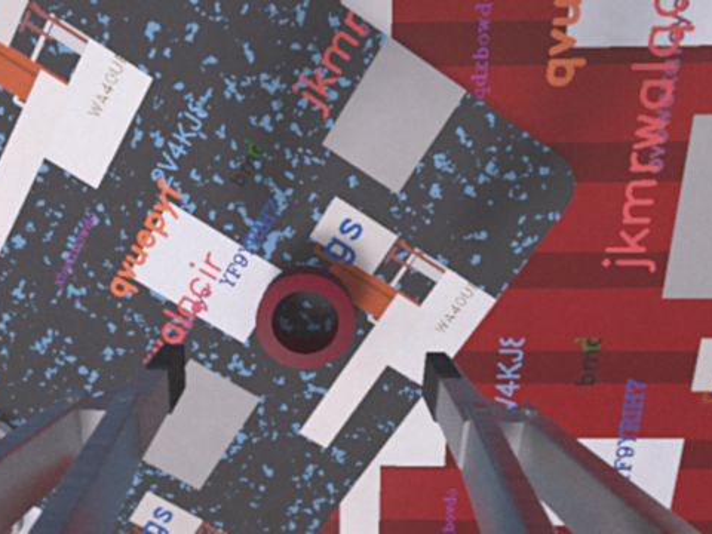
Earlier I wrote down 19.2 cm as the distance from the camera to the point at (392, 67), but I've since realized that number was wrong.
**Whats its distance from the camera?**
20.2 cm.

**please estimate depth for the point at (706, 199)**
Approximately 22.9 cm.

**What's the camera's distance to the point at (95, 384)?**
Roughly 22.7 cm.

